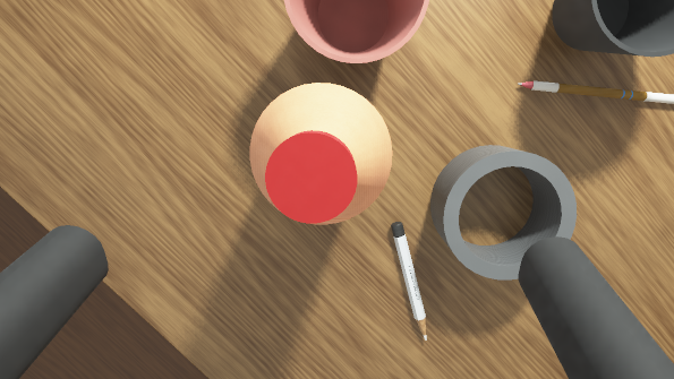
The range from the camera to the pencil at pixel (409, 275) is 36.3 cm.
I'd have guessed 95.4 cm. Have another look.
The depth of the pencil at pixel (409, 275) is 36.3 cm.
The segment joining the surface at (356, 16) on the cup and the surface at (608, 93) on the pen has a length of 20.9 cm.
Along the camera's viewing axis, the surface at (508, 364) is 38.8 cm out.
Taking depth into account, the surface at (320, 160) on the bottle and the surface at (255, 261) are 25.4 cm apart.
